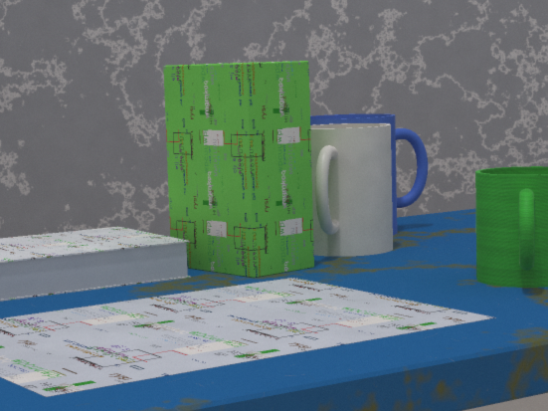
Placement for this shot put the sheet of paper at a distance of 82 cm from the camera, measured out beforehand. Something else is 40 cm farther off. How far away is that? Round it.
122 cm.
